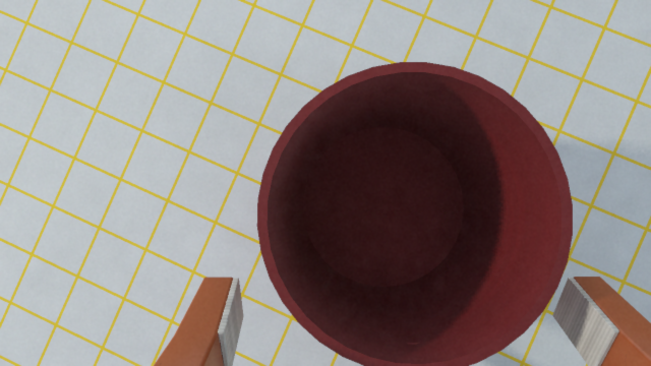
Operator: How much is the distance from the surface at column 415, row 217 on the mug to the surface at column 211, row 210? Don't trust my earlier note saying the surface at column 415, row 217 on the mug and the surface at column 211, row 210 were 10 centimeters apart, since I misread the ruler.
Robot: 11 centimeters.
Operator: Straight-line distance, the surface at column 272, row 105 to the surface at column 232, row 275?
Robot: 9.5 centimeters.
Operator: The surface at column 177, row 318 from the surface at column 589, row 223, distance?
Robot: 22.4 centimeters.
